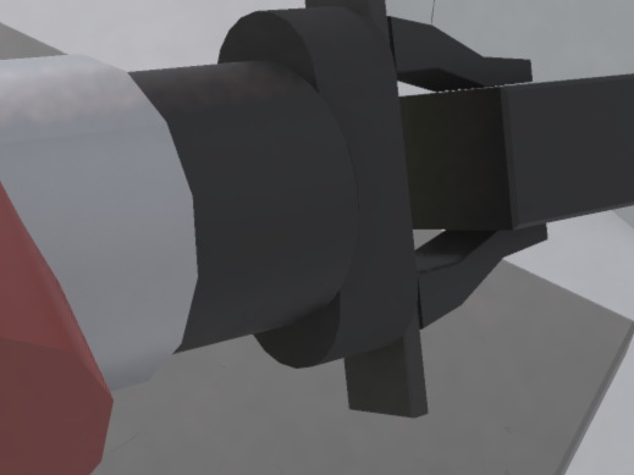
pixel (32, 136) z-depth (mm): 268
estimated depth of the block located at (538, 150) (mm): 370
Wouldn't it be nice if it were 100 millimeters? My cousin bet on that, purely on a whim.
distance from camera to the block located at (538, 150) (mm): 370
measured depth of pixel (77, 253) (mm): 268
